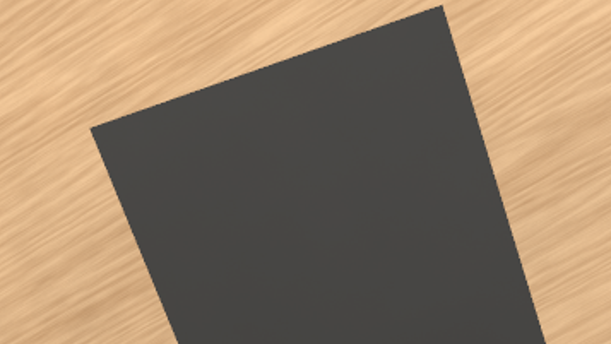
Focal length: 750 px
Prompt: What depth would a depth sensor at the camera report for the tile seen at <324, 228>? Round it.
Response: approx. 9in

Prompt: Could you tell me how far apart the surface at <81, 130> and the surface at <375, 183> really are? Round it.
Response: approx. 3in

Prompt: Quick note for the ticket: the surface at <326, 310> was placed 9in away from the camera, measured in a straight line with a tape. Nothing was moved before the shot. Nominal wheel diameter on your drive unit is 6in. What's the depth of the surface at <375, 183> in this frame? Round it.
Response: approx. 9in

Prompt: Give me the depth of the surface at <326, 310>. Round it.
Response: 9in

